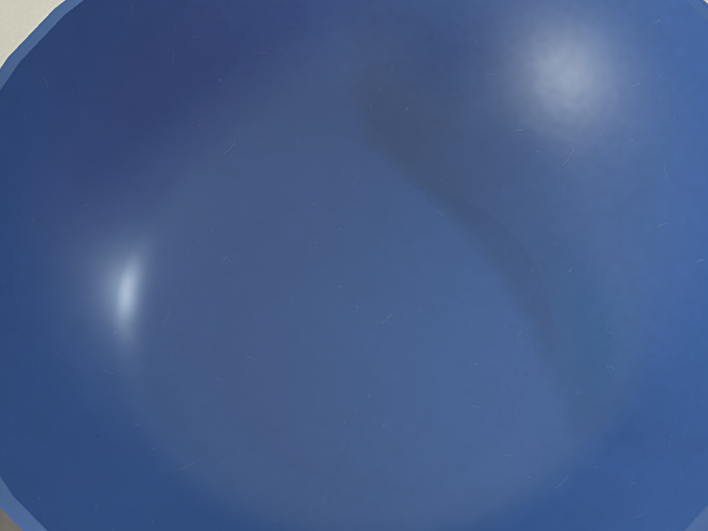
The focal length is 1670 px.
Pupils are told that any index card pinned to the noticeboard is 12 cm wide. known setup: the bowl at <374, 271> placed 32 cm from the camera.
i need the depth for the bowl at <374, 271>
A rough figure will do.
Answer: 32 cm, as you mentioned.
